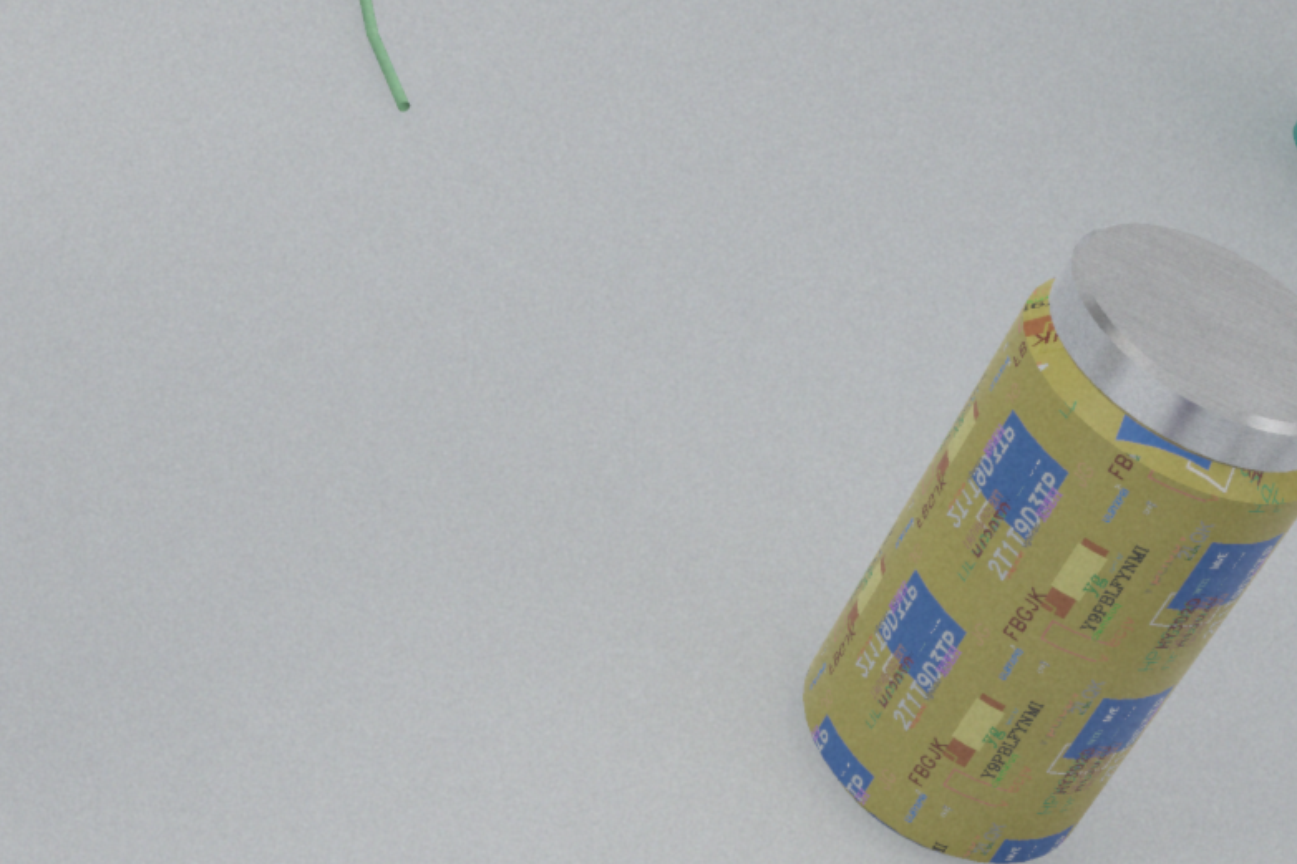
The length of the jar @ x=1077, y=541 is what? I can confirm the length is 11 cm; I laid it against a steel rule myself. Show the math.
Actual size = 11.0 cm (your figure)
There's nothing to calculate: the length is 11.0 cm.
